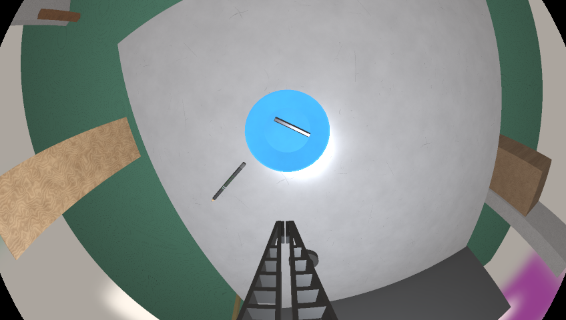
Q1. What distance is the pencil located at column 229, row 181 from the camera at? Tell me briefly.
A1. Roughly 0.415 meters.

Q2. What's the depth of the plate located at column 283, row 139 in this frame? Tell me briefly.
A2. About 0.383 meters.

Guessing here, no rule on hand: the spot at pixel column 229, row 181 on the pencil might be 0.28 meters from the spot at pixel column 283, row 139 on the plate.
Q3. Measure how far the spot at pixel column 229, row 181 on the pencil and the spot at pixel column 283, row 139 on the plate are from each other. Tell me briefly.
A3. I get 0.154 meters.

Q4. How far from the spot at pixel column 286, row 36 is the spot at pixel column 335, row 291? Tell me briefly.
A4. Approximately 0.854 meters.

